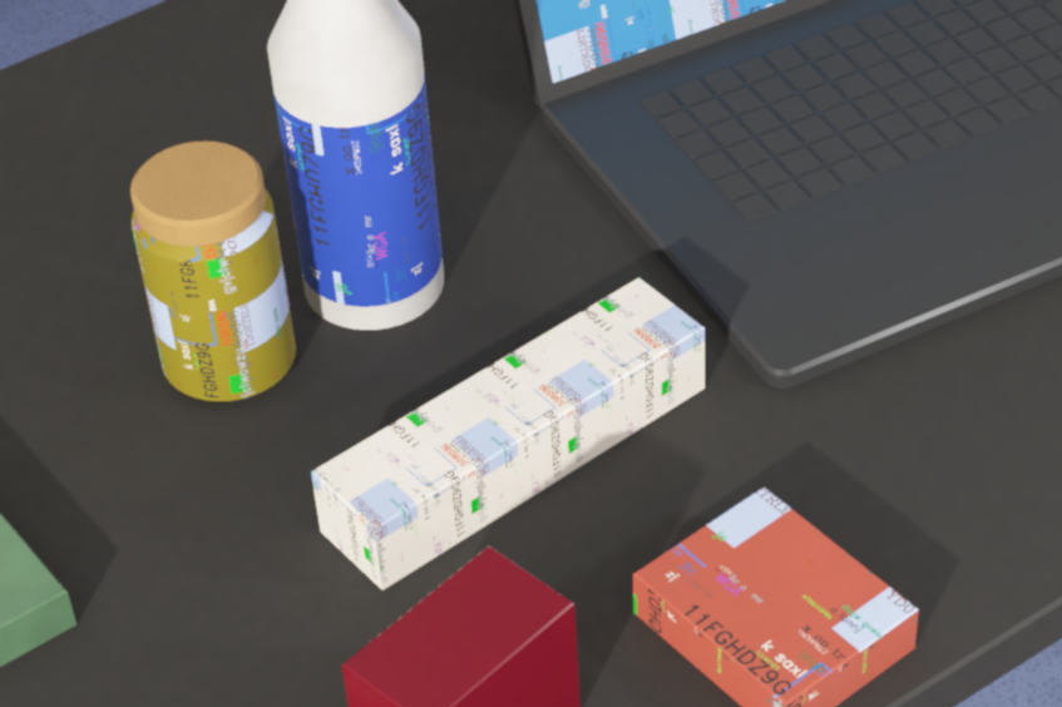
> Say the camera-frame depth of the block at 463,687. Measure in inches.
38 in
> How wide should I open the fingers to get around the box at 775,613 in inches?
3.9 in
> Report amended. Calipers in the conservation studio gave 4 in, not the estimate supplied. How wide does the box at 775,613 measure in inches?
4 in
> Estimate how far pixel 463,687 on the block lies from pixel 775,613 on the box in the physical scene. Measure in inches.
6.1 in
